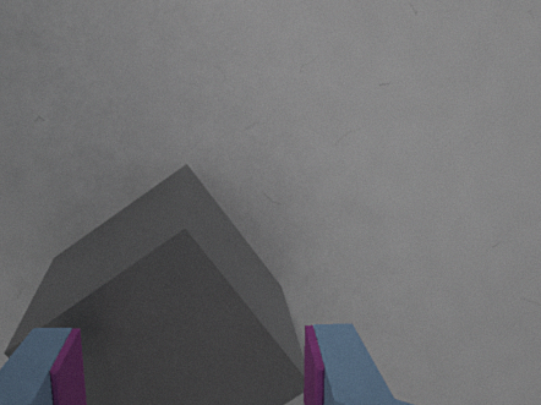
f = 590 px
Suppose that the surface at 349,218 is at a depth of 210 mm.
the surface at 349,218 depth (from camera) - 210 mm
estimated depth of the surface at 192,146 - 194 mm
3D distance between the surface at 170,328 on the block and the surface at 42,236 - 73 mm
